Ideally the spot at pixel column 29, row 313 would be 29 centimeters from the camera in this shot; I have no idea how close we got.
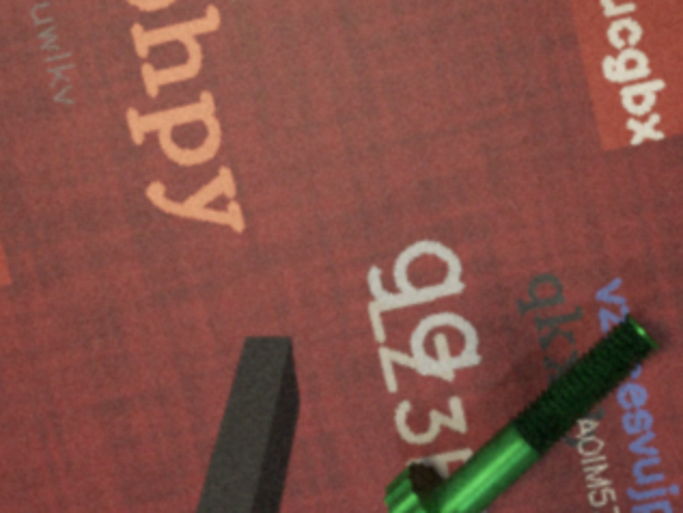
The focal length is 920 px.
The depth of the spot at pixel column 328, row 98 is 19.1 centimeters.
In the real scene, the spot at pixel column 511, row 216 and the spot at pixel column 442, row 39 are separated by 3.9 centimeters, point to point.
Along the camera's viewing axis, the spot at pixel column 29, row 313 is 21.1 centimeters out.
